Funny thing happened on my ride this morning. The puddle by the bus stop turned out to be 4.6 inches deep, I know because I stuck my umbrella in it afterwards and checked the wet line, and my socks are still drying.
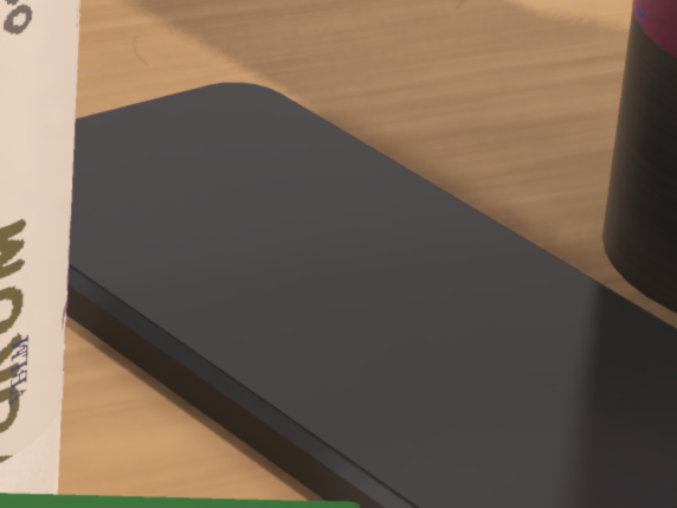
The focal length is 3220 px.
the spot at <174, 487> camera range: 17.2 inches
